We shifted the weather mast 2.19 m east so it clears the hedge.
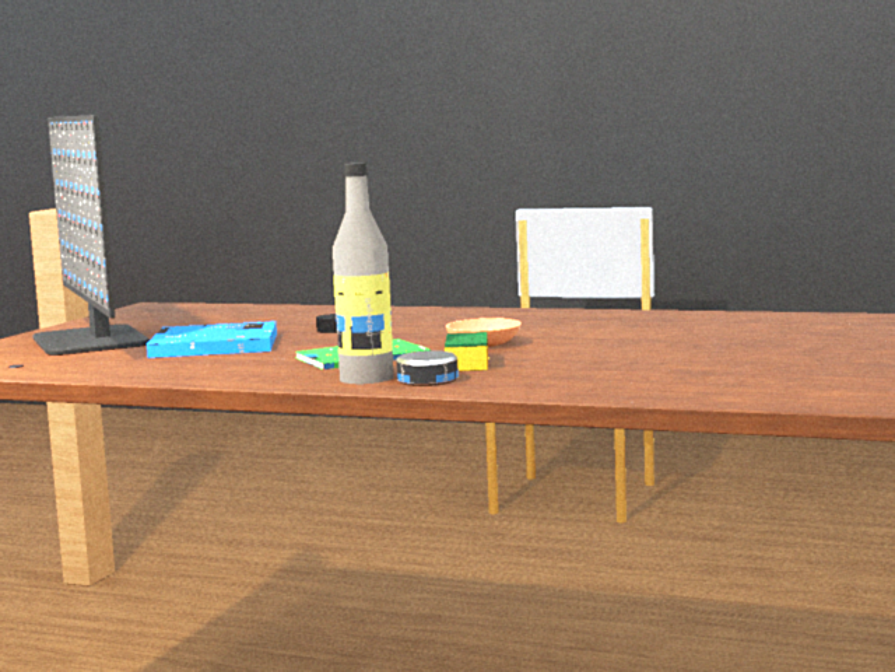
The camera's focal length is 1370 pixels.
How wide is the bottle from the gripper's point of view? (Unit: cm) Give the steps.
Depth ≈ 189.0 cm
Opposite edges: (335, 274), (388, 271)
Size in the image = √((388 − 335)² + (274 − 271)²) = 53 px
True size = depth × size in the image / focal length = 189.0 × 53 / 1370 = 7.3 cm
